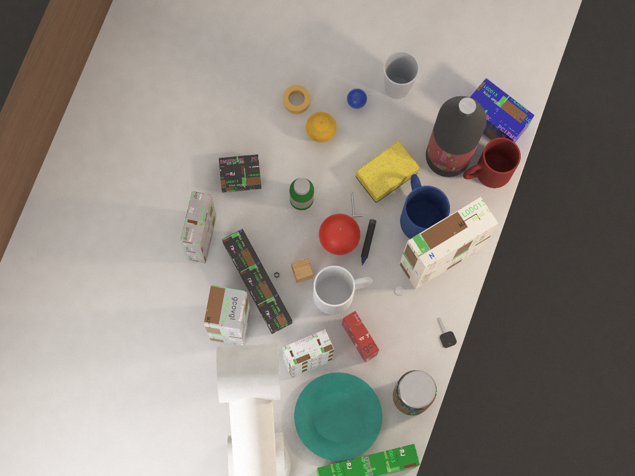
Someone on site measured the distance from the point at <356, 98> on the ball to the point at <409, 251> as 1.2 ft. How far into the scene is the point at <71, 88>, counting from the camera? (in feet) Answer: 8.9 ft
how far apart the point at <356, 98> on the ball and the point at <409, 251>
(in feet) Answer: 1.2 ft
